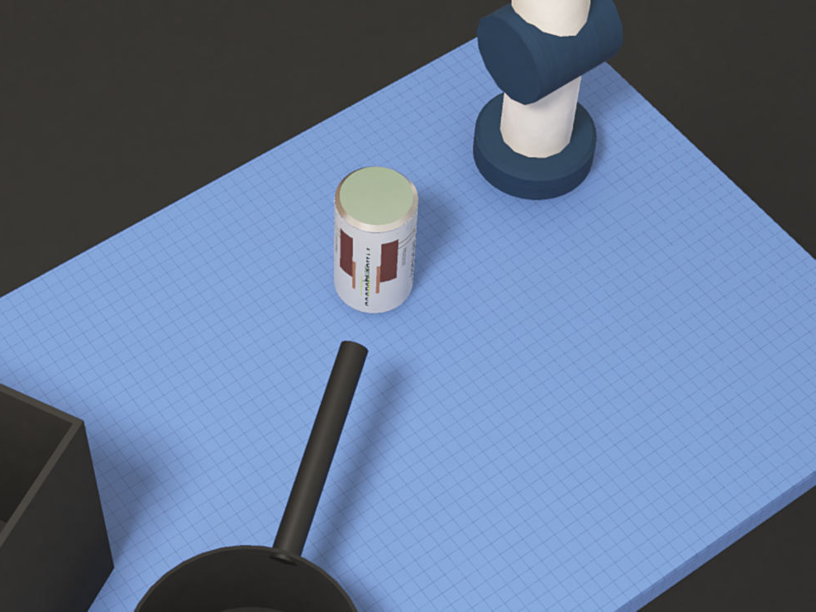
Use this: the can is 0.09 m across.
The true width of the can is 0.09 m.
